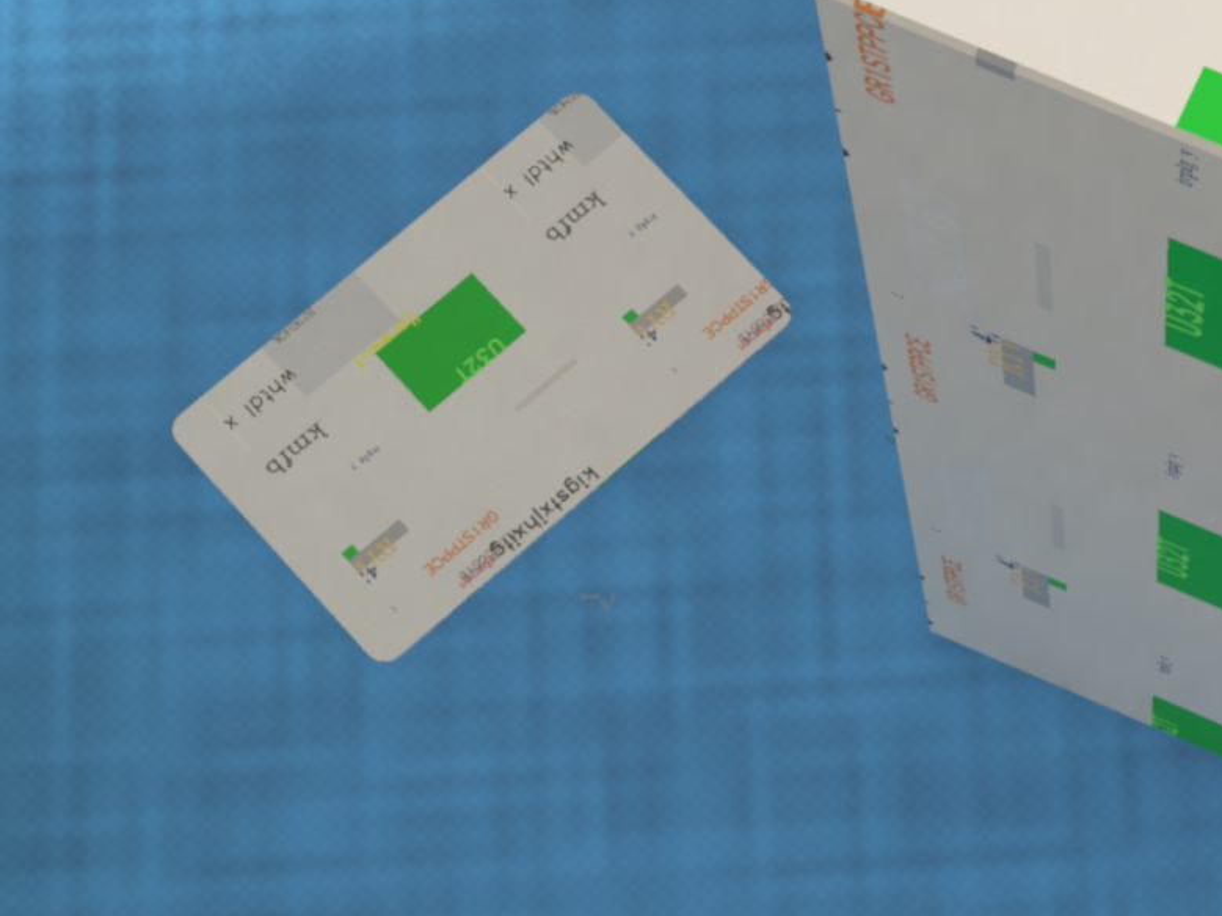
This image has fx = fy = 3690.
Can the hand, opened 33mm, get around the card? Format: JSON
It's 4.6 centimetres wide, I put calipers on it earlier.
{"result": false}
